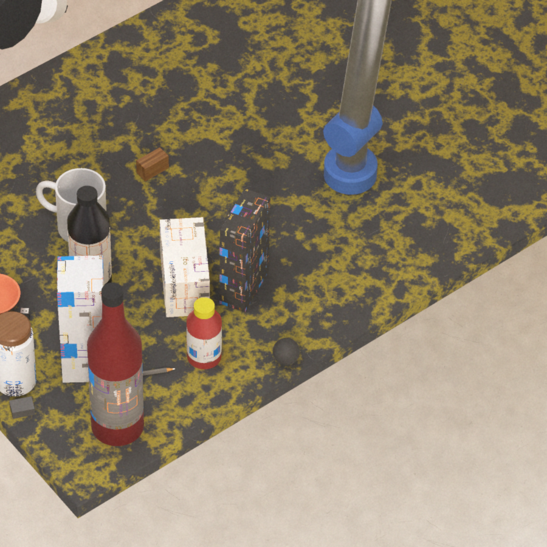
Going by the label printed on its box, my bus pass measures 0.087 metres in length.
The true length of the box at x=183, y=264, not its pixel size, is 0.14 metres.
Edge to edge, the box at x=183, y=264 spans 0.07 metres.
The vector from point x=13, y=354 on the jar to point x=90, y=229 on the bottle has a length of 0.23 metres.
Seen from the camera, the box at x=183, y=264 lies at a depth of 4.19 metres.
